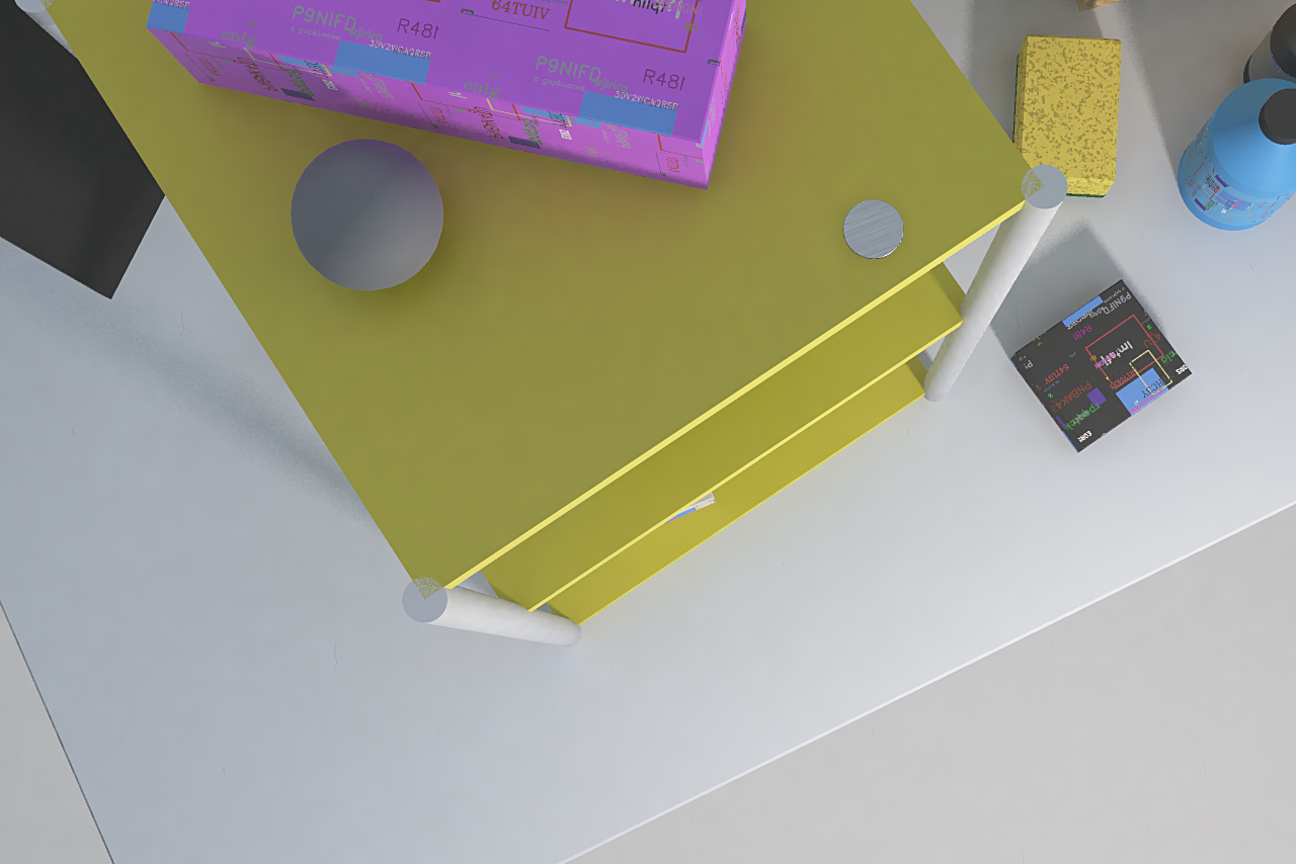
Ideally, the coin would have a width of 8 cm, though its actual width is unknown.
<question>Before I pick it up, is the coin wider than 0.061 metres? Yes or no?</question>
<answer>no</answer>
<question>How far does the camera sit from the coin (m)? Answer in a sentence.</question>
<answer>The coin sits 0.747 metres from the camera.</answer>
